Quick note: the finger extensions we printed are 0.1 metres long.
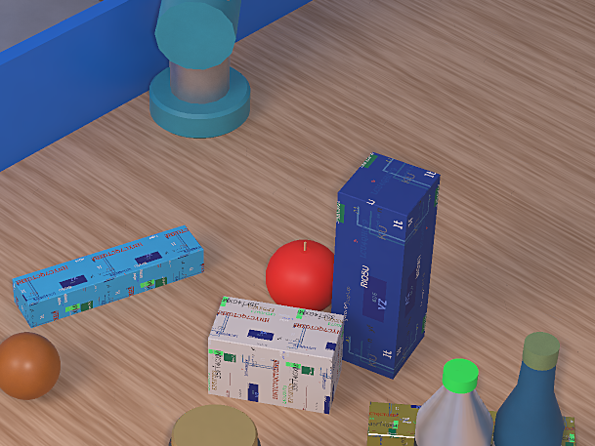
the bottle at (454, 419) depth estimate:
1.56 metres
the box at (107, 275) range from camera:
1.89 metres
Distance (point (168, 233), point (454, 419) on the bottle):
0.5 metres
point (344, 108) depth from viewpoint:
2.2 metres
